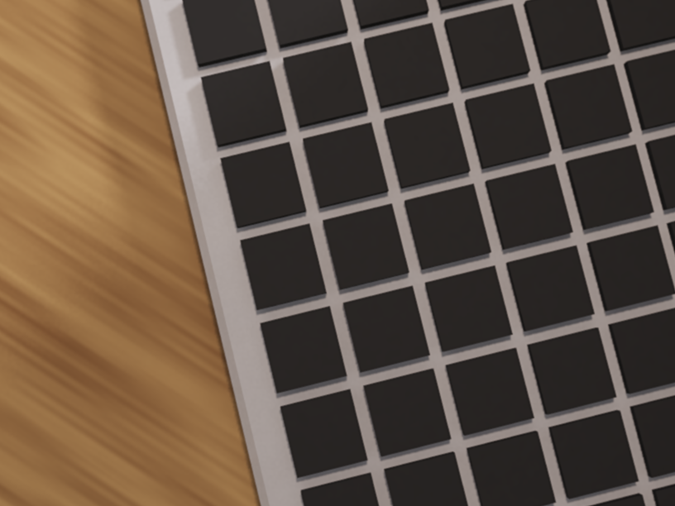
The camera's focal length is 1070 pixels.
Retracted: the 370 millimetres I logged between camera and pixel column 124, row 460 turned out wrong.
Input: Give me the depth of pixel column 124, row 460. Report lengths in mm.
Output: 250
